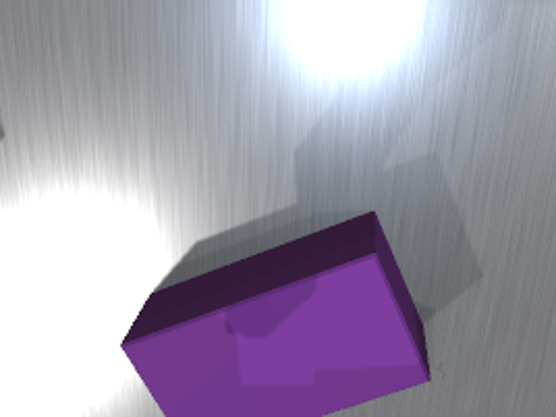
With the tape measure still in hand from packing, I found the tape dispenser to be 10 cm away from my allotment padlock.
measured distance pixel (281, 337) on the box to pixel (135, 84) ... 7.5 cm
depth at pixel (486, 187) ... 18.8 cm
